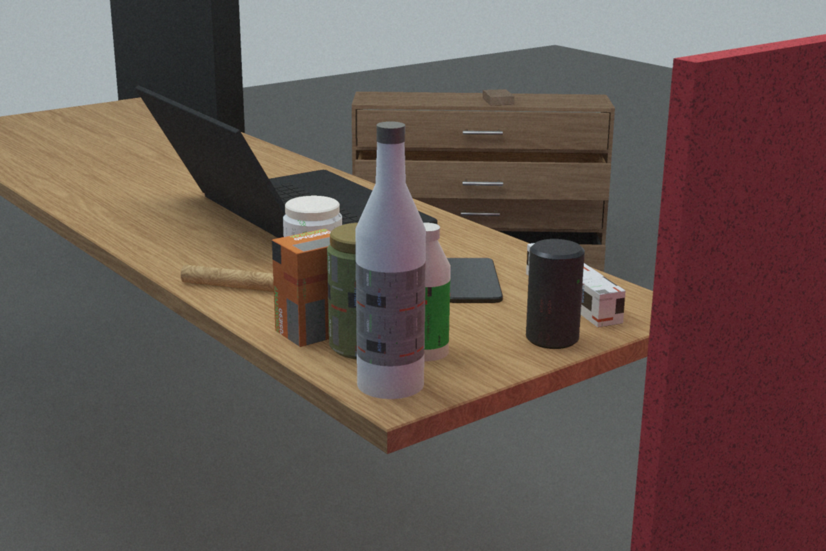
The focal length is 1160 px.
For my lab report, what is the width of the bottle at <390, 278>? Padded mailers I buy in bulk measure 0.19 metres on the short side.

About 0.07 metres across.

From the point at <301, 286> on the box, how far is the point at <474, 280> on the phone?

Around 0.31 metres.

